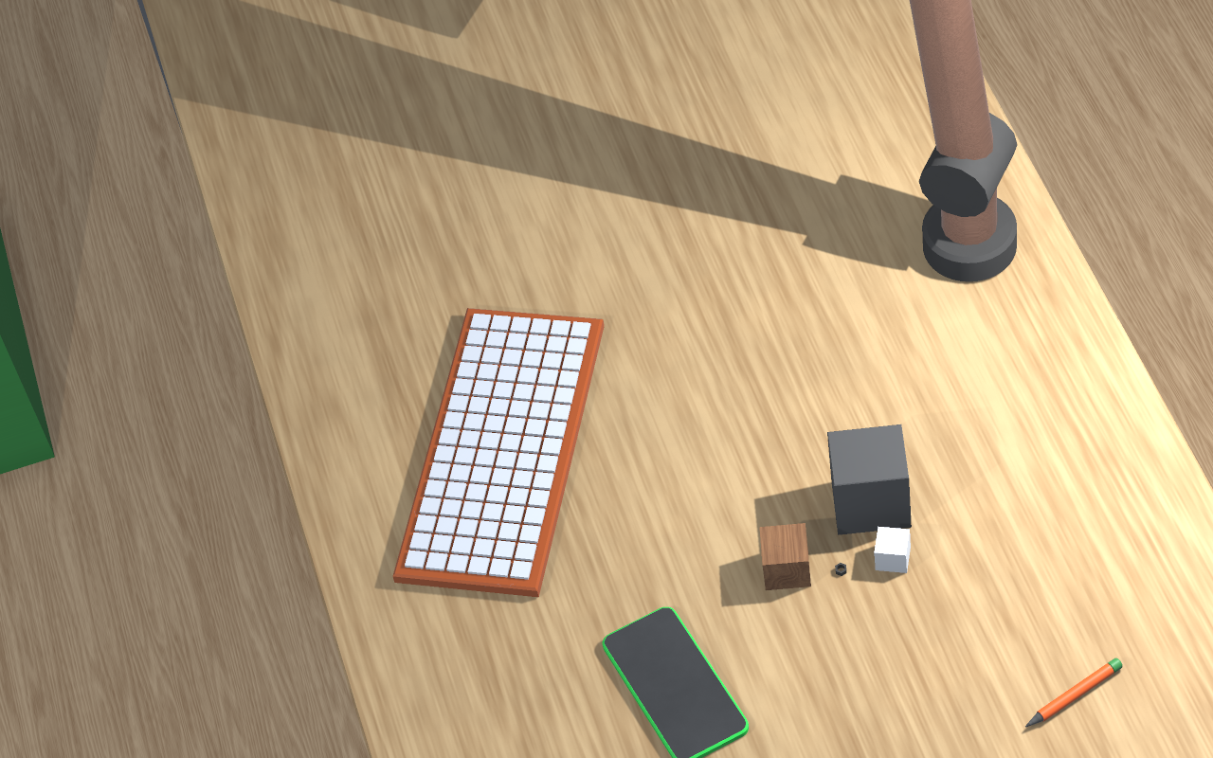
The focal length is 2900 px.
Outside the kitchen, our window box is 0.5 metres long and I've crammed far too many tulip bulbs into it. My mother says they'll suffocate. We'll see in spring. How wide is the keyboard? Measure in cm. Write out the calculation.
Depth: about 259.6 cm
Edge pixels: (432, 435), (569, 467)
Size in the image = sqrt((569 - 432)^2 + (467 - 435)^2) = 141 px
Actual size = depth * size in the image / focal length = 259.6 * 141 / 2900 = 12.6 cm
